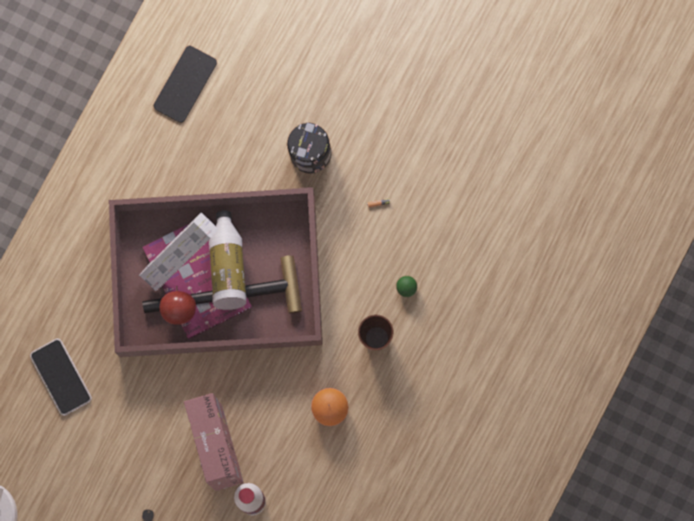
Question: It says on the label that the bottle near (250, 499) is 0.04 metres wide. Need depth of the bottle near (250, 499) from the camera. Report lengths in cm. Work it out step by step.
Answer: Physical size = 4.0 cm (from the question)
Edges: (240, 509), (260, 489)
Size in the image = √((260 - 240)² + (509 - 489)²) = 28 px
Focal length ≈ 2590 px
Depth = focal length × physical size / size in the image = 2590 × 4.0 / 28 = 370.0 cm
